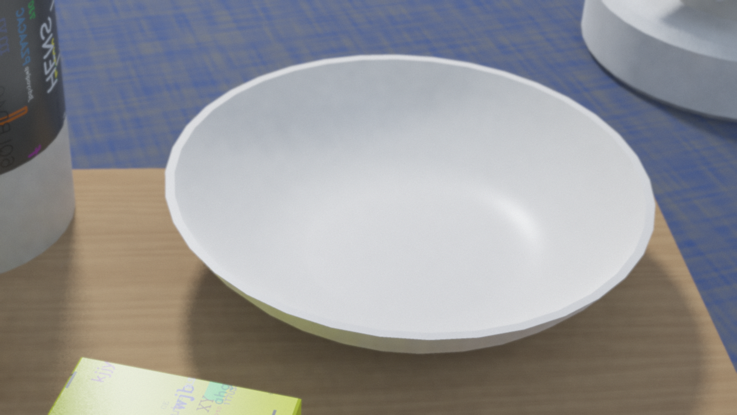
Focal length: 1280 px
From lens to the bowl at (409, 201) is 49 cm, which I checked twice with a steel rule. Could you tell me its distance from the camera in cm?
You said it's 49 centimetres.
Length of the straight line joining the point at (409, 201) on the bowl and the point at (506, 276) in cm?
Straight line: 5.4 centimetres.
